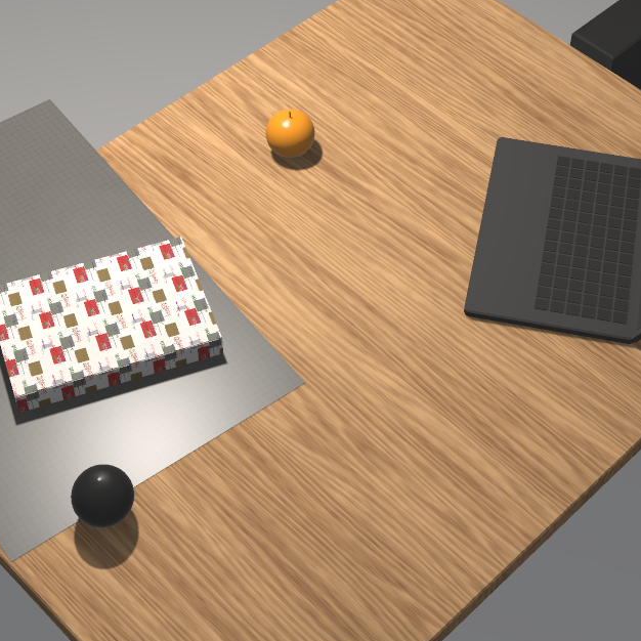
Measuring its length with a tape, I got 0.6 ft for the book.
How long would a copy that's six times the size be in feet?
Going by the figure you gave, it's 3.6 ft.

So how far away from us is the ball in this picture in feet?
The depth is 3.9 ft.

